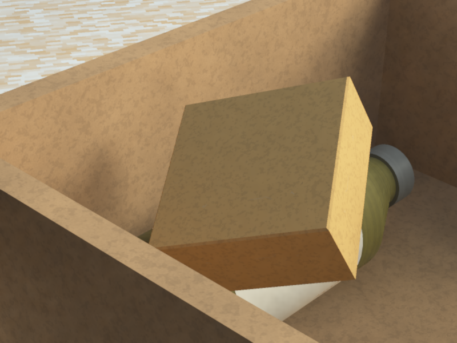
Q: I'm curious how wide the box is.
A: 7.8cm
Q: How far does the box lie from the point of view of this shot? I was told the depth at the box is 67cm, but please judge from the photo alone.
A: 38.1cm
